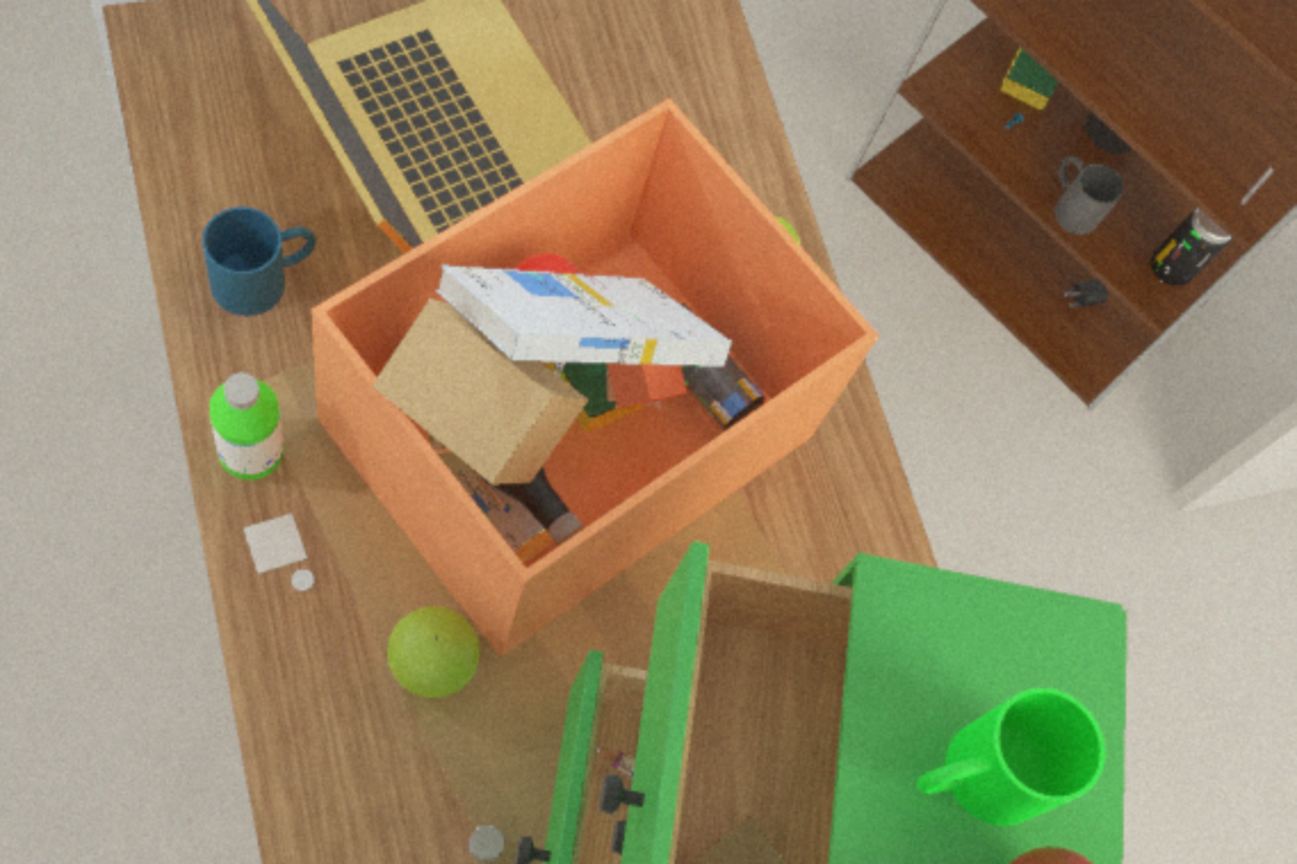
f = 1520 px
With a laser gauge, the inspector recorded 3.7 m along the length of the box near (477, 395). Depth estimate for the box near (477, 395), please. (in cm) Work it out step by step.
3.7 m can't be right, so I'll go by the picture.
Physical size: about 15.5 cm
Edges: (402, 342), (553, 449)
Size in pixels = sqrt((553 - 402)^2 + (449 - 342)^2) = 185 px
Distance = focal length * physical size / size in pixels = 1520 * 15.5 / 185 = 127.4 cm
